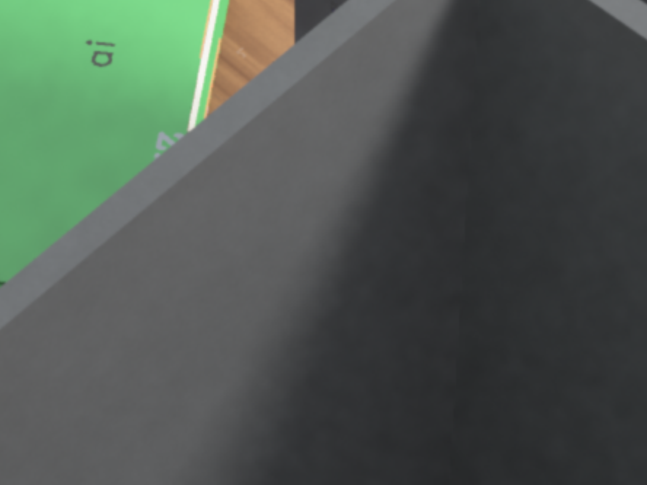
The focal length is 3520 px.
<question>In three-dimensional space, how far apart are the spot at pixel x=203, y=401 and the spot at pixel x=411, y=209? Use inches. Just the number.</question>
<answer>1.7</answer>
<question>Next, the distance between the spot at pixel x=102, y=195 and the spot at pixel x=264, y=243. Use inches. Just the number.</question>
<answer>8.5</answer>
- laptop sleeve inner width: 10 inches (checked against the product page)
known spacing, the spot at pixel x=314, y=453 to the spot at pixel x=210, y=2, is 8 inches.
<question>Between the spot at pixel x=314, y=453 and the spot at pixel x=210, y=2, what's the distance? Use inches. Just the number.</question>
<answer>8</answer>
